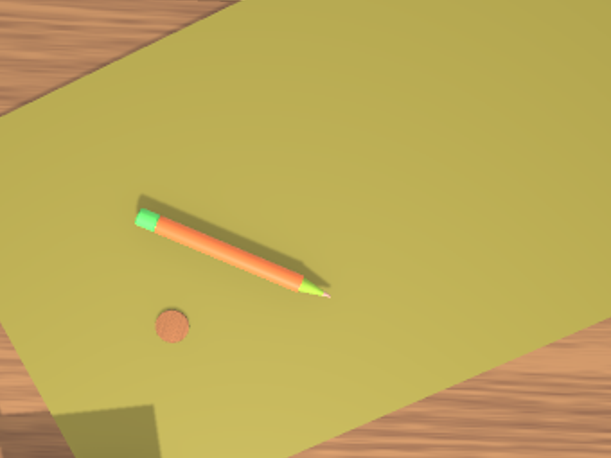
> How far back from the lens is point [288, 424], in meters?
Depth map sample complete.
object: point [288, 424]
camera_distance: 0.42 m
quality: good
0.42 m.
